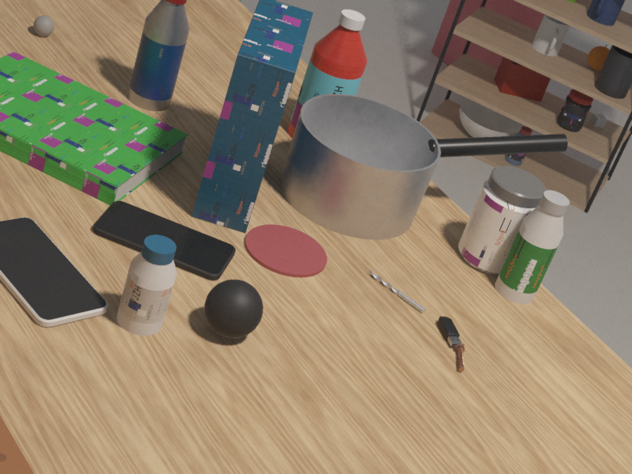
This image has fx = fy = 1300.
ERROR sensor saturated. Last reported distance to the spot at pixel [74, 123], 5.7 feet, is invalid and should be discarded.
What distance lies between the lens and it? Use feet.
4.8
